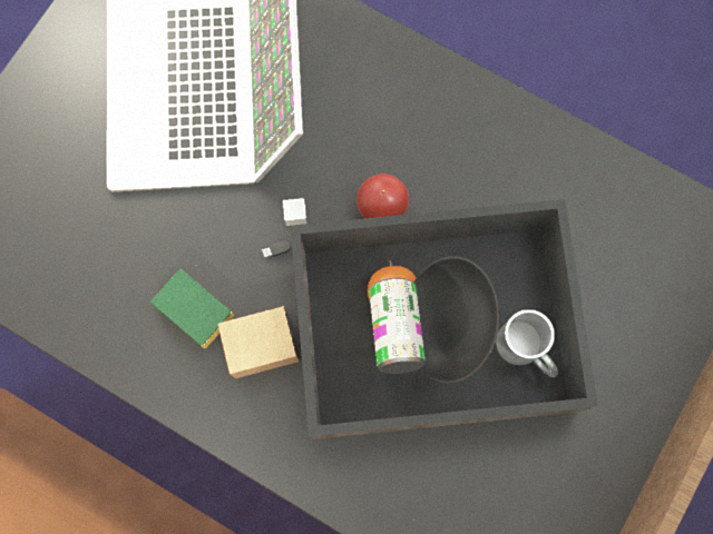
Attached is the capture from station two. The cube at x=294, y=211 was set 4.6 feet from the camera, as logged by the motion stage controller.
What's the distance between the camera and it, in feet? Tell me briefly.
I'll go with the given 4.6 feet.

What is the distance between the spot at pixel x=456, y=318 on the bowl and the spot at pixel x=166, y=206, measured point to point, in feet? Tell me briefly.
I get 1.6 feet.

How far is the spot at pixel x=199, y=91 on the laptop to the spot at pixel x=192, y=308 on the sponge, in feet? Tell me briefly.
I get 1.2 feet.

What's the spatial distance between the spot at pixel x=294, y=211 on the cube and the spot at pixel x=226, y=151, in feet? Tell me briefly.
It comes to 0.5 feet.

